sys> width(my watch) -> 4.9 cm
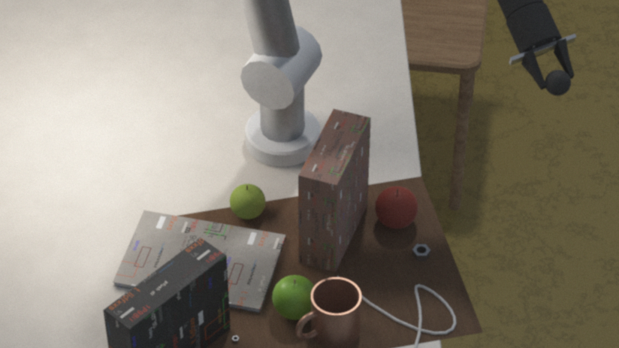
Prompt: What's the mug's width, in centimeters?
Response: About 8 cm.

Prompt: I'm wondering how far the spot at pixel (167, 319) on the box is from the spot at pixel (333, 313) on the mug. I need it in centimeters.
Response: About 26 cm.

